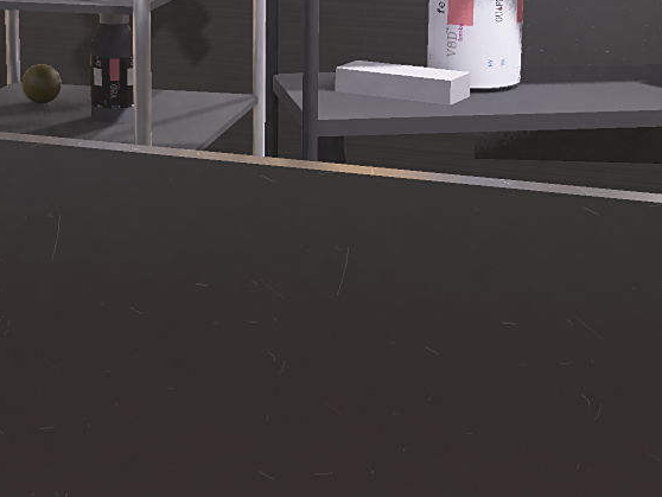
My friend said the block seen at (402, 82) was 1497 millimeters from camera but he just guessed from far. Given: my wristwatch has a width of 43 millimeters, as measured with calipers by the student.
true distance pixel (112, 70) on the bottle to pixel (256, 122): 220 millimeters
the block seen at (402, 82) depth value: 1317 millimeters
